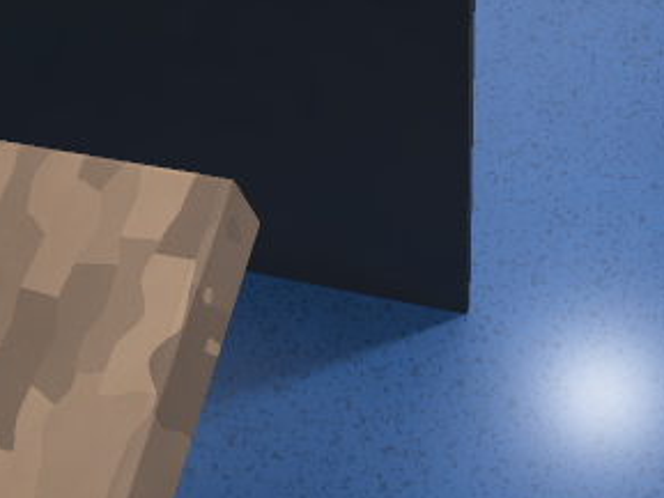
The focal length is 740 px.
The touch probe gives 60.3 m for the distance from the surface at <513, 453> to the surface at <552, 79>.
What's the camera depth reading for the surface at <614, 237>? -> 108.7 cm
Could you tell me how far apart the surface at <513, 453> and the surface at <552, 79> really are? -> I think there's been a mix-up: it looks like 60.3 cm, not 60.3 m.
